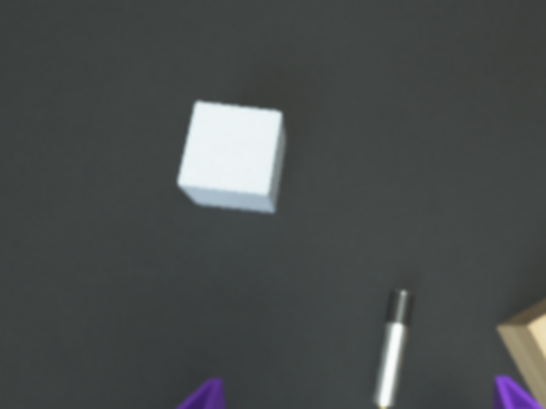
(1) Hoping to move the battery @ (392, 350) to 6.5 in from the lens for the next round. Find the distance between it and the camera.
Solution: 9.1 in.
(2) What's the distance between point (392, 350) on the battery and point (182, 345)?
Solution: 3.4 in.
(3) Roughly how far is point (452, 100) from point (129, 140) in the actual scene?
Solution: 6.1 in.
